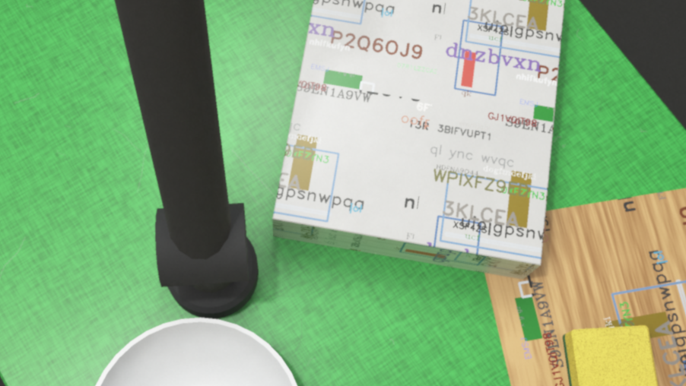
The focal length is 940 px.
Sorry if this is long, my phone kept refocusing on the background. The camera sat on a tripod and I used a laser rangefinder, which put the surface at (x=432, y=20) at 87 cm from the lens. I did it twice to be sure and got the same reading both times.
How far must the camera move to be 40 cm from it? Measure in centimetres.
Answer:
47 cm.
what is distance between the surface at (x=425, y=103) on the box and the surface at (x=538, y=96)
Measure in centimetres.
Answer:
10.4 cm.
